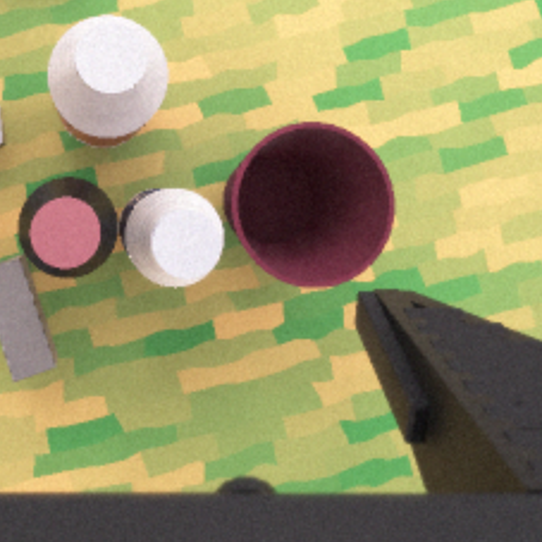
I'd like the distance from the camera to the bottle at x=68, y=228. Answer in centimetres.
The z-distance from the camera to the bottle at x=68, y=228 is 31.8 cm.
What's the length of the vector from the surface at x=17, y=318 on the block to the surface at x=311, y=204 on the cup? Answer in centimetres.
A string stretched from the surface at x=17, y=318 on the block to the surface at x=311, y=204 on the cup would measure 19.3 cm.
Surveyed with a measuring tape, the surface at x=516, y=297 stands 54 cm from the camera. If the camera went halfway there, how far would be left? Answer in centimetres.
That comes to 27 cm.
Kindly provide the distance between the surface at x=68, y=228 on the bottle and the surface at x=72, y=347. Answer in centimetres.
As the crow flies, the surface at x=68, y=228 on the bottle to the surface at x=72, y=347 is 17.2 cm.
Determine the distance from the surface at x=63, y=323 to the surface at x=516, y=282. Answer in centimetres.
A string stretched from the surface at x=63, y=323 to the surface at x=516, y=282 would measure 29.1 cm.
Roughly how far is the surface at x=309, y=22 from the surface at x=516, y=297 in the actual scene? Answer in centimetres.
Going straight from the surface at x=309, y=22 to the surface at x=516, y=297 covers 22.1 cm.
